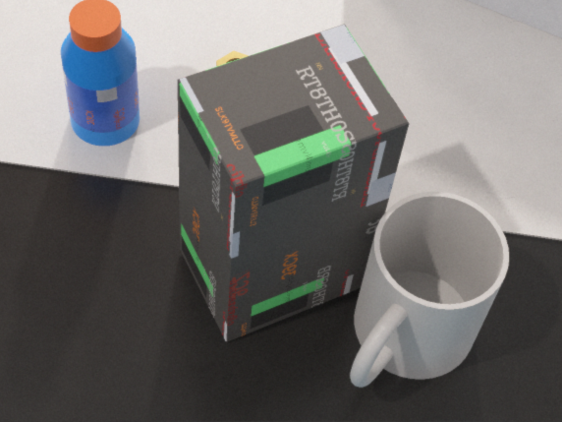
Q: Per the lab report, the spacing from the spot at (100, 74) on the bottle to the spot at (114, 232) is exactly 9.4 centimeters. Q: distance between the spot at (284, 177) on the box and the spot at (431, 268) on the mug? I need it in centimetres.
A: 17.5
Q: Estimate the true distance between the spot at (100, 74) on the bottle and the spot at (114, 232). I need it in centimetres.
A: 9.4
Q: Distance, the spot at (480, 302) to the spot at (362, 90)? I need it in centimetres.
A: 12.4
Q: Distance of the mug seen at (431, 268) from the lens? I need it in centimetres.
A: 67.4
